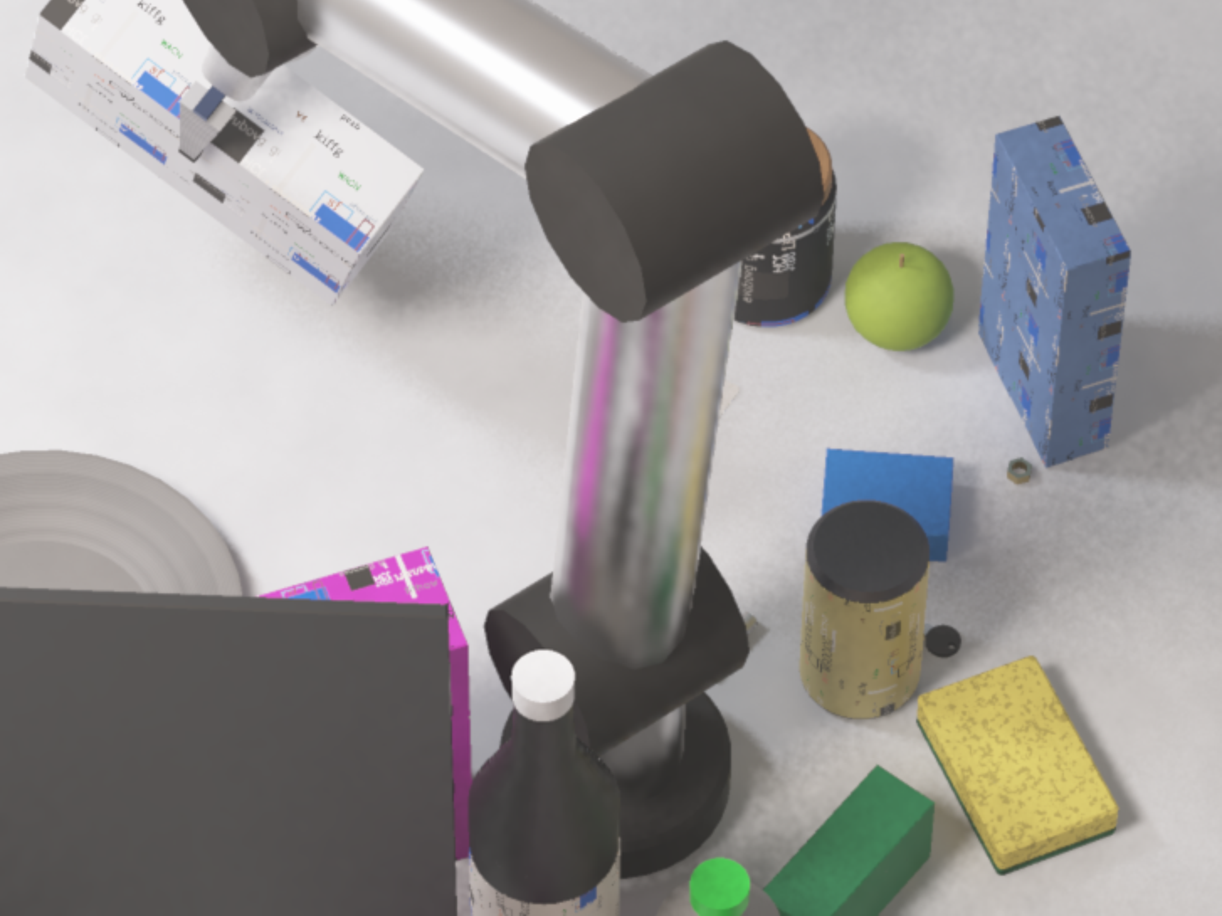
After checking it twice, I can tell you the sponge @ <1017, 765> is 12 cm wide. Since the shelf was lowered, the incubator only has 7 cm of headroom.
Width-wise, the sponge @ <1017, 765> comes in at 12 cm.
